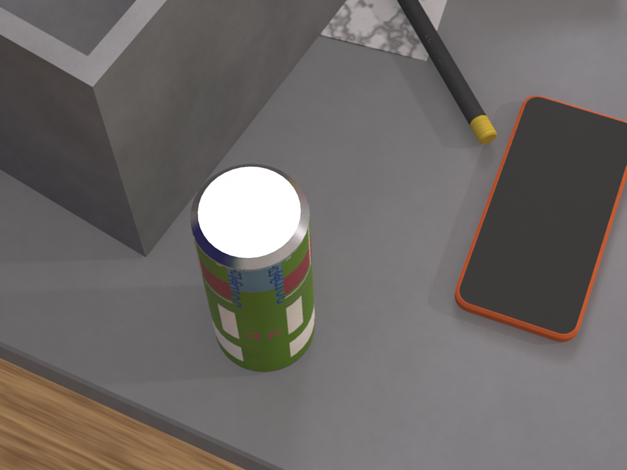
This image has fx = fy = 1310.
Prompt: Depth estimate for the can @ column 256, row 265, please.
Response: 567 millimetres.

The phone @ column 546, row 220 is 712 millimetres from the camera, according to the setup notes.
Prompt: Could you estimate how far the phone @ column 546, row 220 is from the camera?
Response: 712 millimetres.

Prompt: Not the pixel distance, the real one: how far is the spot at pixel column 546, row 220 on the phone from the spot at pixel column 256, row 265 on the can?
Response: 211 millimetres.

